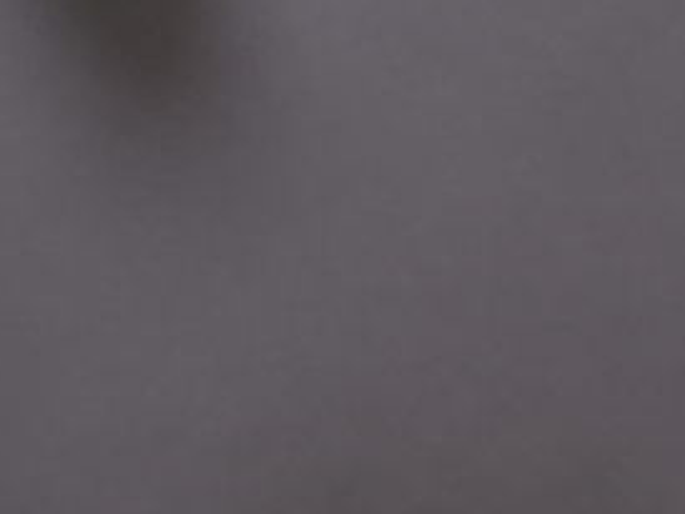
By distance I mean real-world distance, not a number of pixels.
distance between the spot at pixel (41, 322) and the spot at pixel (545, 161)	12 centimetres
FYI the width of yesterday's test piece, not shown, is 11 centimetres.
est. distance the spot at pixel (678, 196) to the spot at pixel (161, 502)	13.9 centimetres
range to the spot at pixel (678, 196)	27.6 centimetres
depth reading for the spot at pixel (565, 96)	26.6 centimetres
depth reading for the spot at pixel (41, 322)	26.3 centimetres
